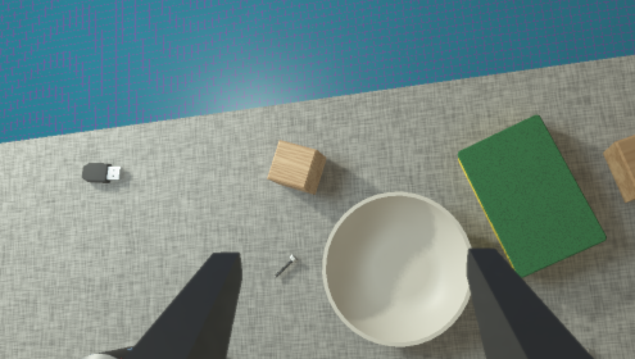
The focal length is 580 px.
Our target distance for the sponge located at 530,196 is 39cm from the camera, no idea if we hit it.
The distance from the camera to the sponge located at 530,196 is 41.6cm.
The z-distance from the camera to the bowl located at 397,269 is 45.3cm.
